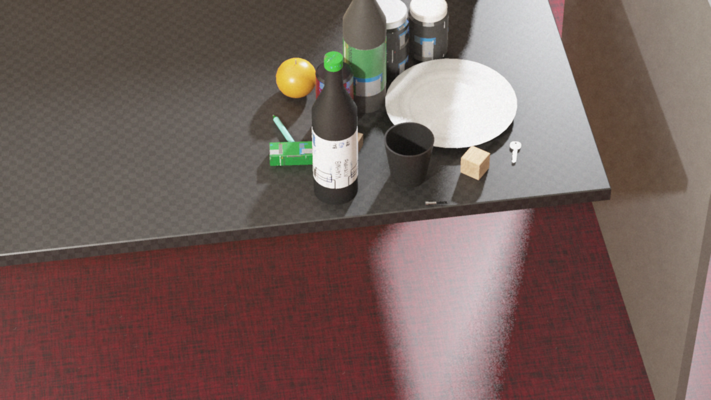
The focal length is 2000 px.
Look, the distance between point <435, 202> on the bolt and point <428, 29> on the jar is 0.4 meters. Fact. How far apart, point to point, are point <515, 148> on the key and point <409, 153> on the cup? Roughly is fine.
0.2 meters
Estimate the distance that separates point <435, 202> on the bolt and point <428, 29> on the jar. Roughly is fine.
0.4 meters
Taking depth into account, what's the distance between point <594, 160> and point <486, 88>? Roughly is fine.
0.3 meters
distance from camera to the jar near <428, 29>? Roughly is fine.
3.9 meters
